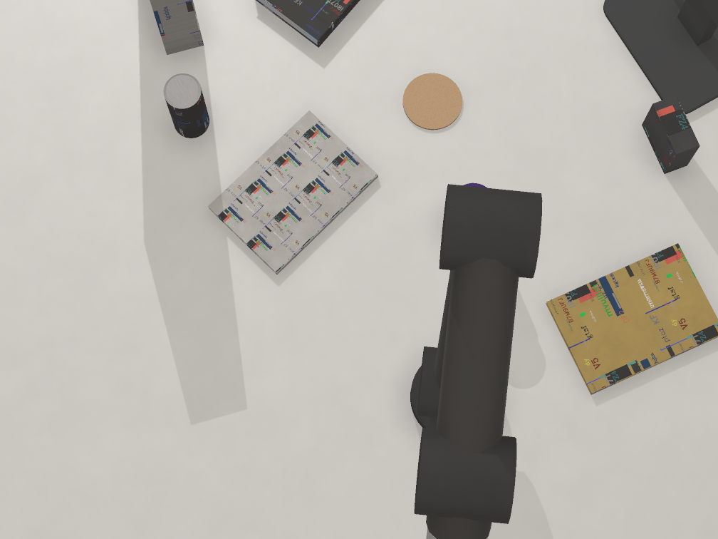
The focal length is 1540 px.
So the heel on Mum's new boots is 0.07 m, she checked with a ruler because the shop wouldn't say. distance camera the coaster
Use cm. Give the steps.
Actual size ≈ 8.8 cm
Edge pixels: (402, 101), (461, 101)
Size in pixels = 461 - 402 = 59 px
Distance from the camera = focal length × actual size / size in pixels = 1540 × 8.8 / 59 = 229.7 cm
